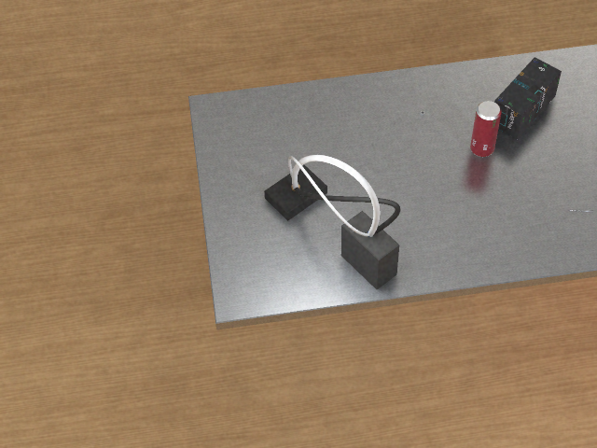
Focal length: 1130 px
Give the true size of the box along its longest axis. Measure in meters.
About 0.18 m
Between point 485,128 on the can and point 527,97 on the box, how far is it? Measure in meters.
About 0.14 m
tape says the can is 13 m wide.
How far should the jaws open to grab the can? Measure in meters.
About 0.05 m, going by the photo. Is 13 m a typo?
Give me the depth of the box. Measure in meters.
About 2.45 m
